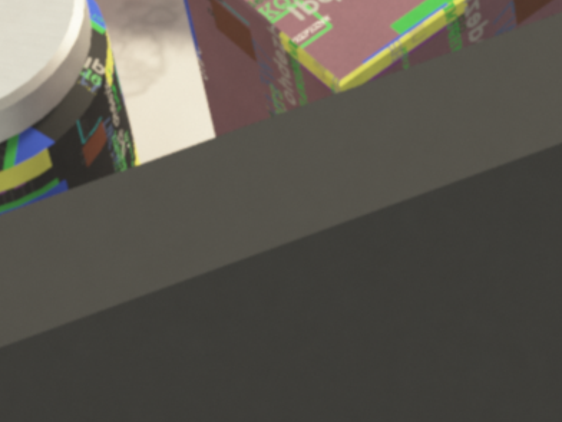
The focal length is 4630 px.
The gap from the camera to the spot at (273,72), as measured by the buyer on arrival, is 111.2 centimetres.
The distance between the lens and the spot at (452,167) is 56.9 centimetres.
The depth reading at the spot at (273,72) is 111.2 centimetres.
